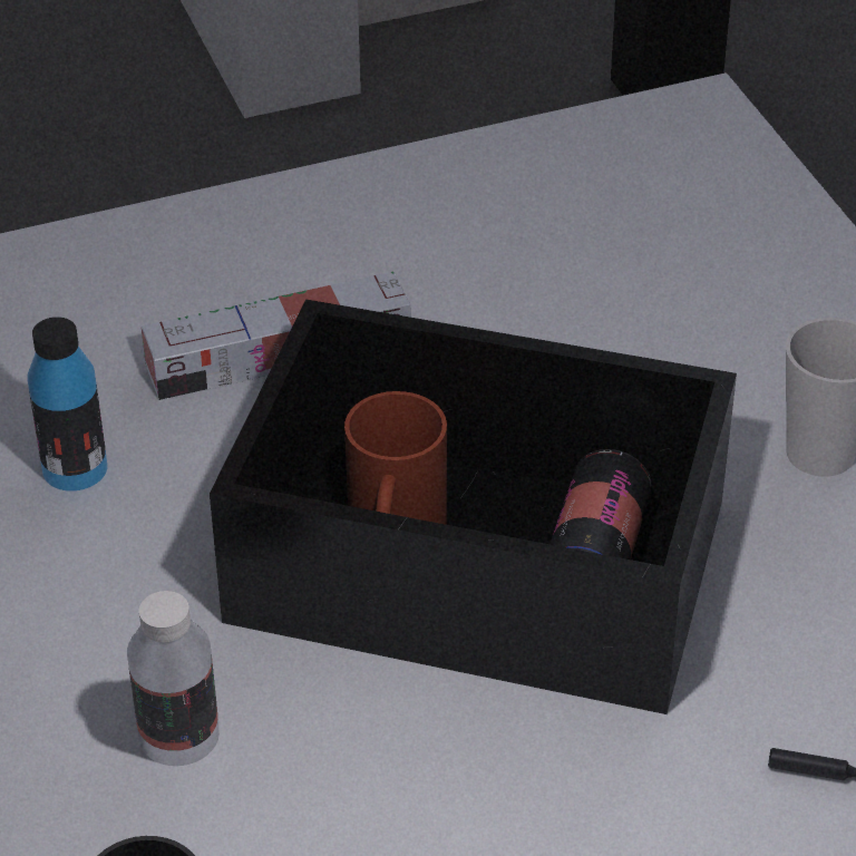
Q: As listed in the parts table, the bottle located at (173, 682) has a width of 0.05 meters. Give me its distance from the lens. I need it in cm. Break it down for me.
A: Physical size ≈ 5.0 cm (given)
Opposite edges: (130, 683), (213, 673)
Size in pixels = sqrt((213 - 130)^2 + (683 - 673)^2) = 84 px
Focal length ≈ 2270 px
Depth = focal length * physical size / size in pixels = 2270 * 5.0 / 84 = 135.1 cm
